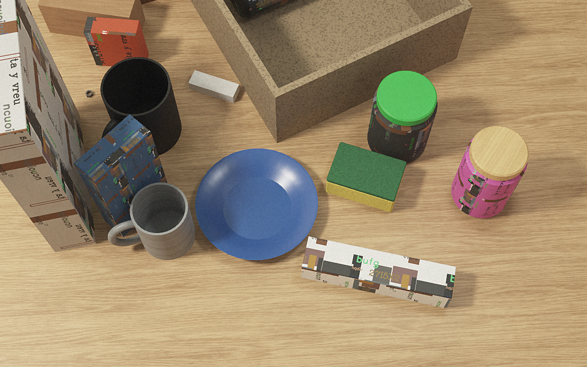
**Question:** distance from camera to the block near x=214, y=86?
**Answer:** 1132 mm

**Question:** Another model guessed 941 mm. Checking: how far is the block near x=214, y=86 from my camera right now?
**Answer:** 1132 mm

